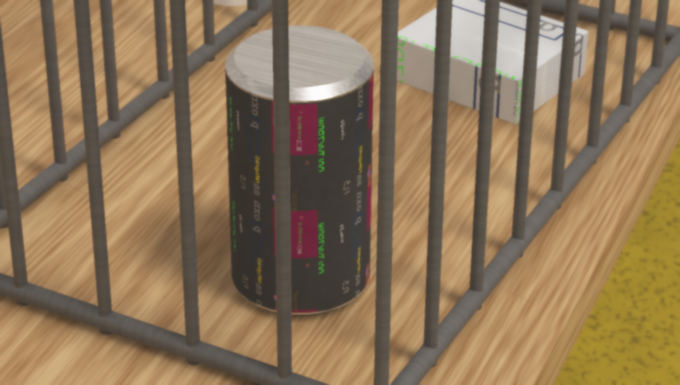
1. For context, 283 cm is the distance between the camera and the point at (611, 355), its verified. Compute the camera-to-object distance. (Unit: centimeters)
283 cm
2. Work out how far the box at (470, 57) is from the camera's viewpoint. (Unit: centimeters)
134 cm
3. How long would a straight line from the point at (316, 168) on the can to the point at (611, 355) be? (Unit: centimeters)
183 cm
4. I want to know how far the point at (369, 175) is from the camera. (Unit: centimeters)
111 cm
